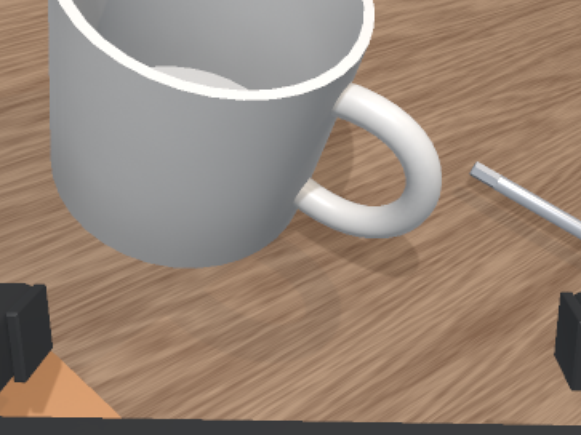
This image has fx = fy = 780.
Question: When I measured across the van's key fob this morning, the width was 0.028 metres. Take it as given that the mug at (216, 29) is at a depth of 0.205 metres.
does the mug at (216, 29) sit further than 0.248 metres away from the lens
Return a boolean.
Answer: false

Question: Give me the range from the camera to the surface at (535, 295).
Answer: The range from the camera to the surface at (535, 295) is 0.206 metres.

